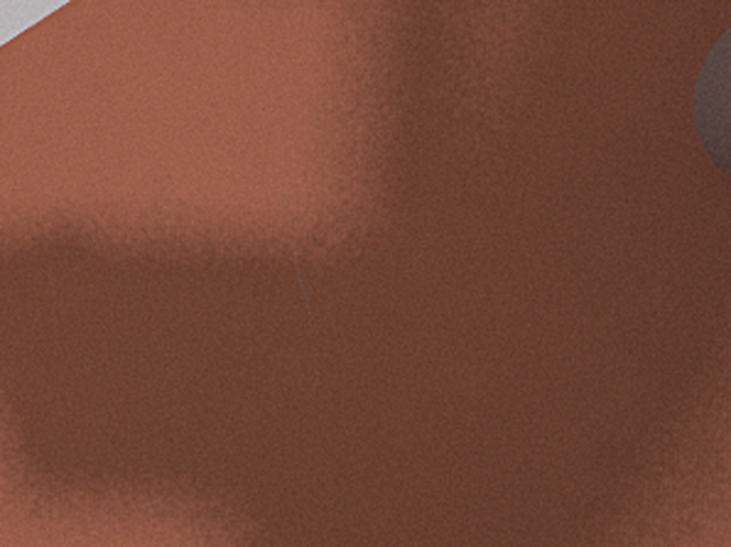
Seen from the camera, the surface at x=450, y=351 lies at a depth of 10.2 inches.
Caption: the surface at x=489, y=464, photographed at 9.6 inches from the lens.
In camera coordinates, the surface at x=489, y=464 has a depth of 9.6 inches.
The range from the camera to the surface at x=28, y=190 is 8.6 inches.
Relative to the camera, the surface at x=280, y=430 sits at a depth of 9.3 inches.
